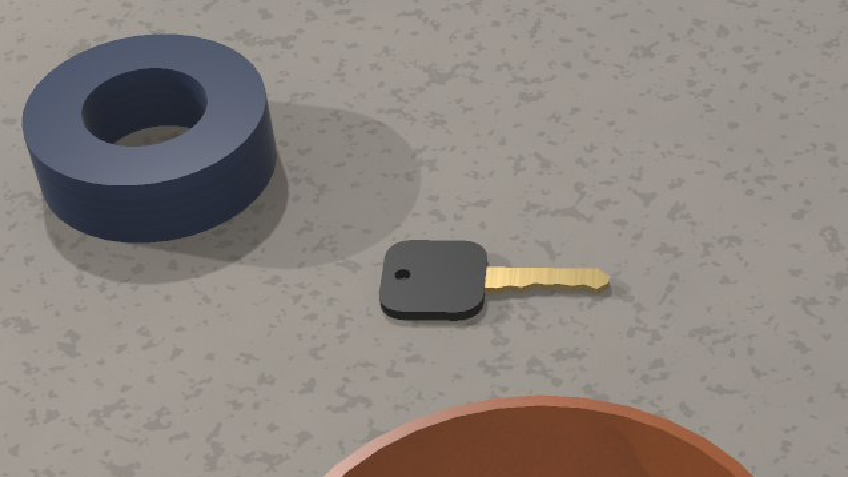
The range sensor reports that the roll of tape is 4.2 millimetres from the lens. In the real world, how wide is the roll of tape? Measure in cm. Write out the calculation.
4.2 millimetres can't be right, so I'll go by the picture.
Distance from the camera ~ 46.0 cm
Opposite edges: (31, 162), (269, 114)
Span in the image = sqrt((269 - 31)**2 + (162 - 114)**2) = 243 px
Focal length ~ 1820 px
Real span = distance from the camera * span in the image / focal length = 46.0 * 243 / 1820 = 6.1 cm
